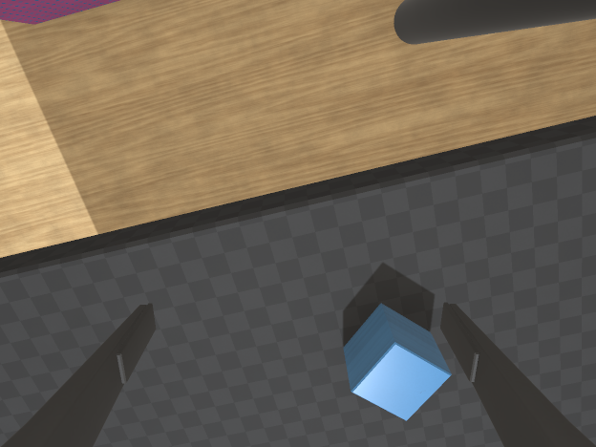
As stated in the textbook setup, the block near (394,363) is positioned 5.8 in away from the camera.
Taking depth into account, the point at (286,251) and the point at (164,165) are 25.9 in apart.
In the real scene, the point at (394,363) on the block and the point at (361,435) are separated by 2.7 in, point to point.
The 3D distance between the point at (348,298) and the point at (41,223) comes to 32 in.
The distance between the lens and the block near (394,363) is 5.8 in.
